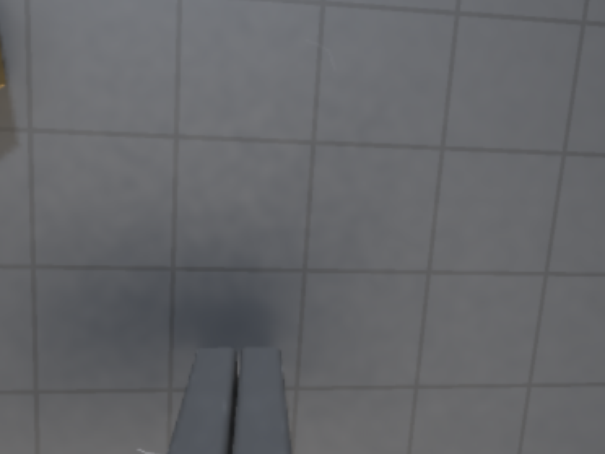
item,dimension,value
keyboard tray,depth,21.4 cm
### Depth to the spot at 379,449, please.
roughly 15.4 cm

